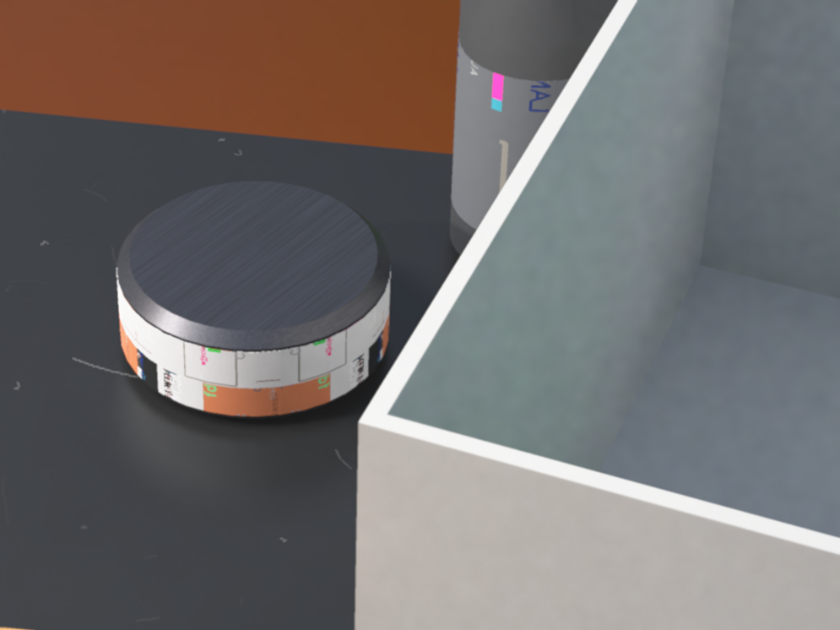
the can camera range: 73 cm.
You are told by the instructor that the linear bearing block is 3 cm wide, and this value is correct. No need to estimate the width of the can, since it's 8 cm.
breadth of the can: 8 cm.
